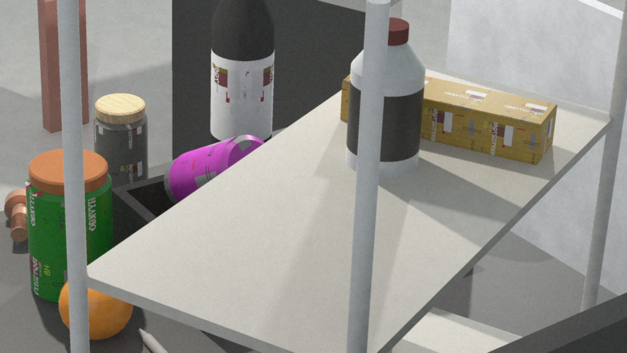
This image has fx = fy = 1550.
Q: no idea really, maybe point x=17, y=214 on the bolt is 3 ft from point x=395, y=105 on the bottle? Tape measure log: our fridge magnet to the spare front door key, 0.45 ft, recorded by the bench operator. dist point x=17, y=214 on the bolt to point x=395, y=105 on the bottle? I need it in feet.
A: 2 ft
